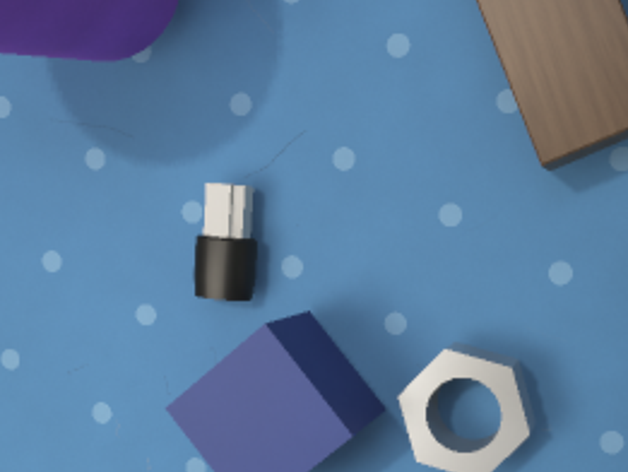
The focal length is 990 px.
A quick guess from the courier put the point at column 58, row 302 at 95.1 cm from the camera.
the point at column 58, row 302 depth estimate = 31.5 cm
